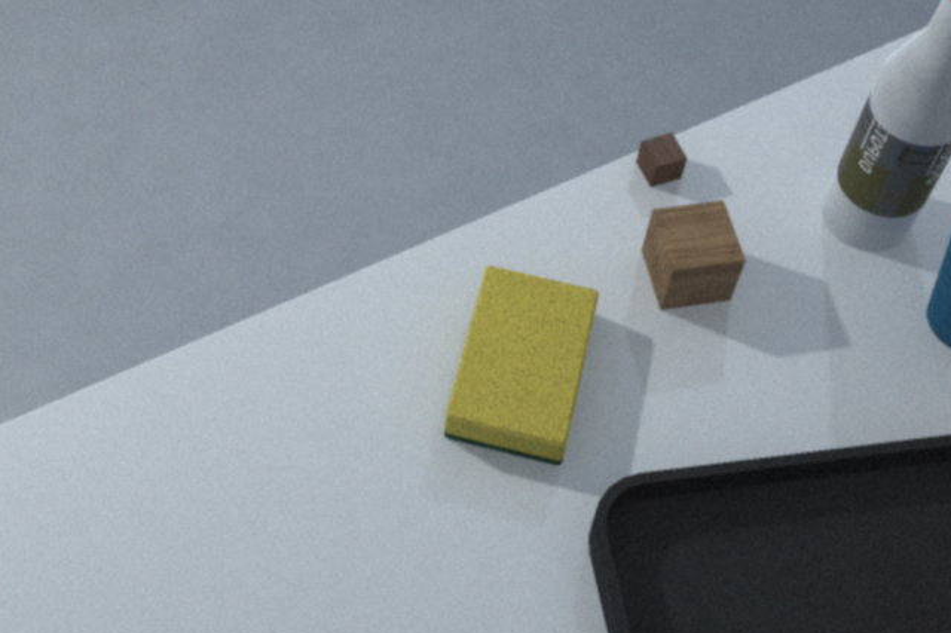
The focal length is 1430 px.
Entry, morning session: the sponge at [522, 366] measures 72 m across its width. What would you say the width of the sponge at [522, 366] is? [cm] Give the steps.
72 m can't be right, so I'll go by the picture.
Depth ~ 86.8 cm
Opposite edges: (464, 350), (579, 378)
Size in pixels = sqrt((579 - 464)**2 + (378 - 350)**2) = 118 px
True size = depth * size in pixels / focal length = 86.8 * 118 / 1430 = 7.2 cm
